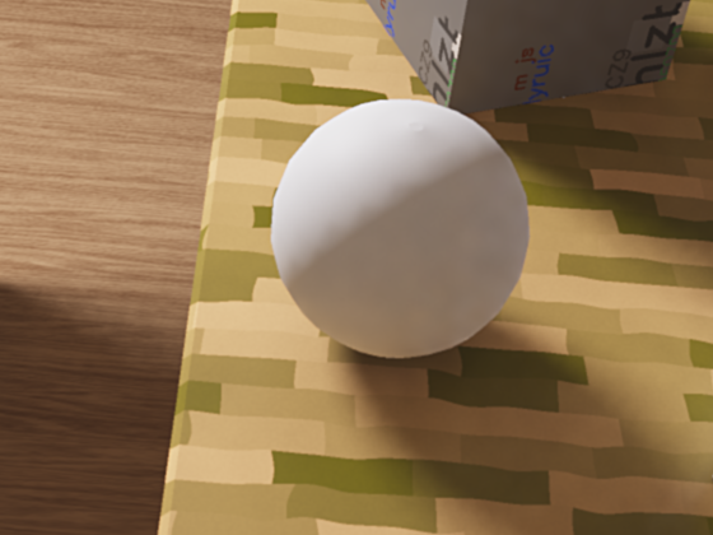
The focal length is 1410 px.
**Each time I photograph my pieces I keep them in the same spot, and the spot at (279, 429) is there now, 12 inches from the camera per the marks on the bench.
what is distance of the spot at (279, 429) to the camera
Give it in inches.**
12 inches.

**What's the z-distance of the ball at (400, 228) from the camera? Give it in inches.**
About 11.2 inches.

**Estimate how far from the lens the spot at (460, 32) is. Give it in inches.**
About 14.7 inches.

